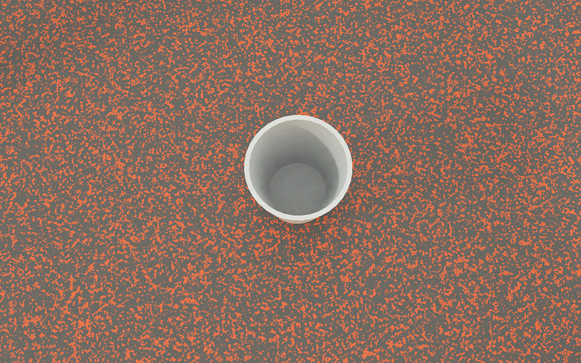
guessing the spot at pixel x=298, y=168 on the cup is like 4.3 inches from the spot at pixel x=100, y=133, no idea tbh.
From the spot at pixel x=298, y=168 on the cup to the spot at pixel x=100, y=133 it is 5.9 inches.
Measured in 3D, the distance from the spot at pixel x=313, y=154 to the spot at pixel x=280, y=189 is 1.5 inches.
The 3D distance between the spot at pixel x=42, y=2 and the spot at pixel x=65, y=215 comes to 6.6 inches.
